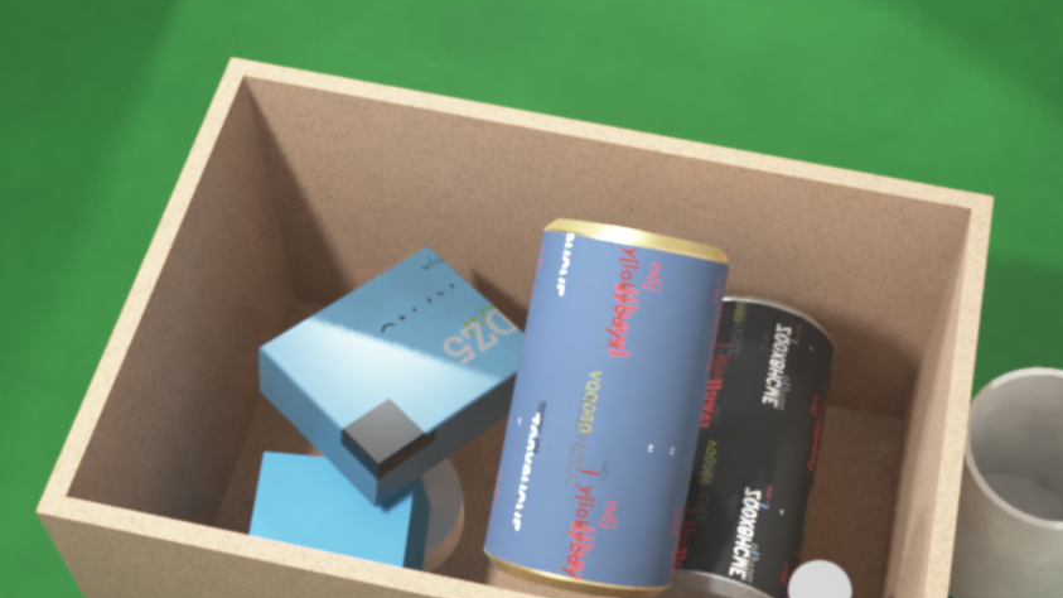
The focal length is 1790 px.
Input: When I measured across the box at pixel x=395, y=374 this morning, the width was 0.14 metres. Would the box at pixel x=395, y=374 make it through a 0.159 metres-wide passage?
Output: Yes
